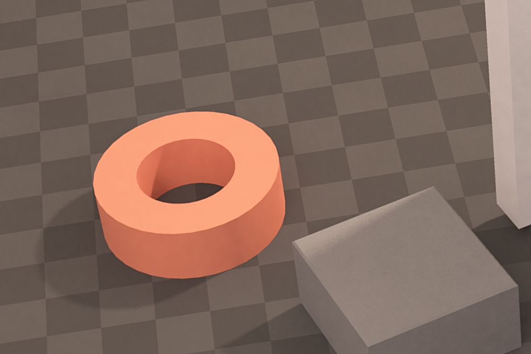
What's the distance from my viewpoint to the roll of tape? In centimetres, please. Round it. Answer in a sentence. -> The camera is separated from the roll of tape by 65 centimetres.
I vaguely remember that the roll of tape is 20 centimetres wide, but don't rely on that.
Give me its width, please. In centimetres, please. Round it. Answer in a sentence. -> The span of the roll of tape from edge to edge is 6 centimetres.
